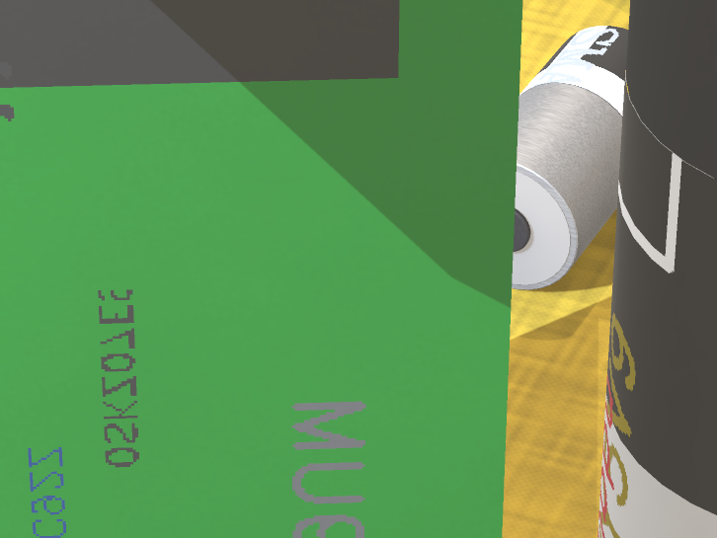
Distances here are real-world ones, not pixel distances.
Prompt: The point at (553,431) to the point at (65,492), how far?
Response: Roughly 203 millimeters.

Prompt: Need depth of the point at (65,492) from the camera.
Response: The depth is 366 millimeters.

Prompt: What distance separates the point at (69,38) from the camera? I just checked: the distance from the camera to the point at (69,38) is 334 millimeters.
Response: It's 334 millimeters.

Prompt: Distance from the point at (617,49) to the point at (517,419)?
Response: 81 millimeters

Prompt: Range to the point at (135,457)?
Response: 364 millimeters from the camera.

